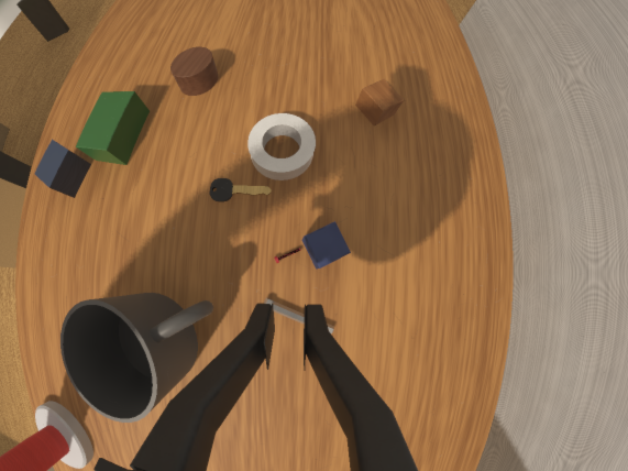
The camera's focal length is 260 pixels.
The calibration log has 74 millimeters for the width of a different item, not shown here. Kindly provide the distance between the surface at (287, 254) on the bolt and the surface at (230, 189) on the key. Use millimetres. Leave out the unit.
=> 72
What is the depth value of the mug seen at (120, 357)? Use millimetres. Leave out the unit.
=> 171
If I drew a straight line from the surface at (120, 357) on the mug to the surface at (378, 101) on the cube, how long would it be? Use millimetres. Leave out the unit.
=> 321
